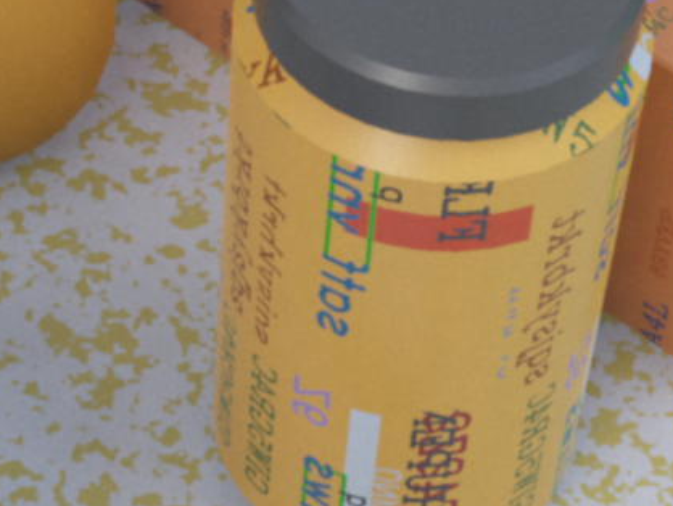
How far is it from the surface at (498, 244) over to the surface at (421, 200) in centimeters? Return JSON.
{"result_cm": 1.9}
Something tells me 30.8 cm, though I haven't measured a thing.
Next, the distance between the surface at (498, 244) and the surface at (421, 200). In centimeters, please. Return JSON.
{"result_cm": 1.9}
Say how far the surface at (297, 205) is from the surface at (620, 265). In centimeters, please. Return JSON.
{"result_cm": 12.5}
